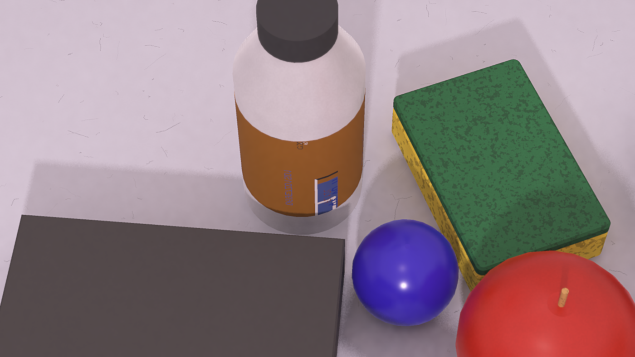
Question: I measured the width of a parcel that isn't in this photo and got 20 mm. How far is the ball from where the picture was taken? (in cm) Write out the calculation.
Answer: Physical size ~ 4.2 cm
Edges: (352, 272), (458, 272)
Apparent size = 458 - 352 = 106 px
Focal length ~ 1430 px
Depth = focal length * physical size / apparent size = 1430 * 4.2 / 106 = 56.7 cm
